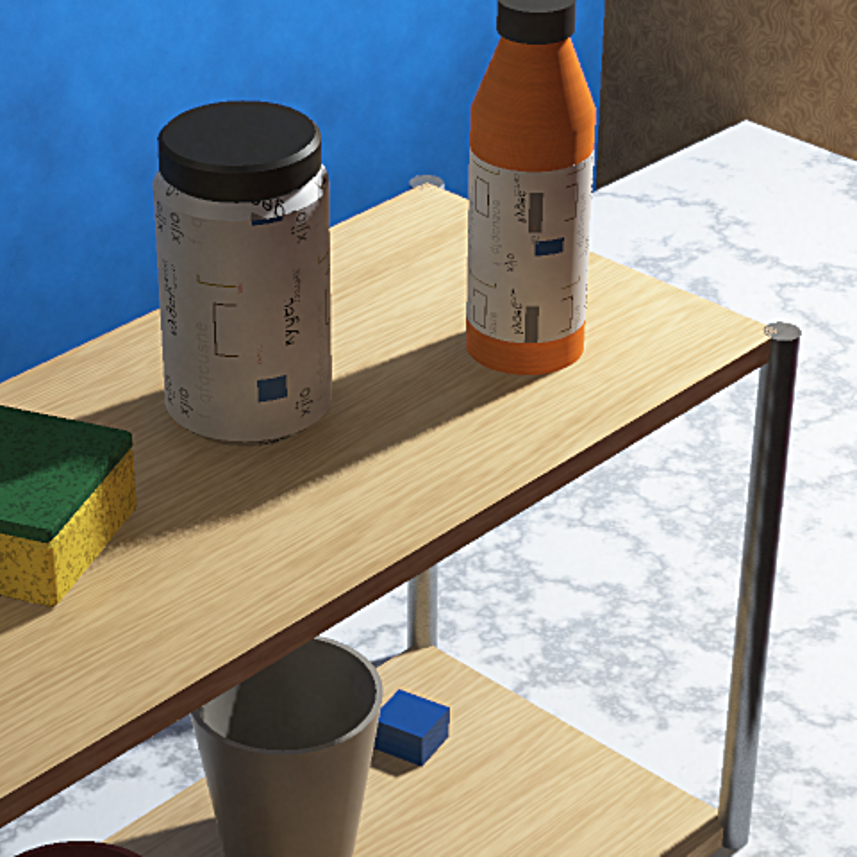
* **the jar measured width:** 0.065 metres
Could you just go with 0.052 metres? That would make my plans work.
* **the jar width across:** 0.065 metres
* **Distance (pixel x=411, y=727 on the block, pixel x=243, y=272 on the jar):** 0.362 metres
